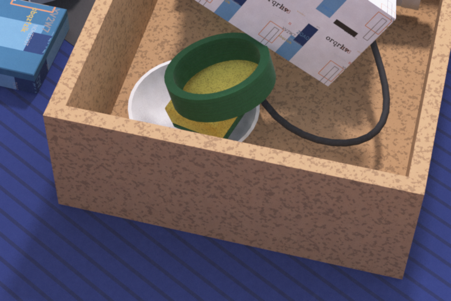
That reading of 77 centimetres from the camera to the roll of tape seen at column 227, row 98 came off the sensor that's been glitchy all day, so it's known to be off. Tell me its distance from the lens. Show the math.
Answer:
True size ~ 9.0 cm
Edges: (170, 96), (271, 58)
Size in the image = sqrt((271 - 170)**2 + (96 - 58)**2) = 108 px
Focal length ~ 1140 px
Distance = focal length * true size / size in the image = 1140 * 9.0 / 108 = 95.0 cm
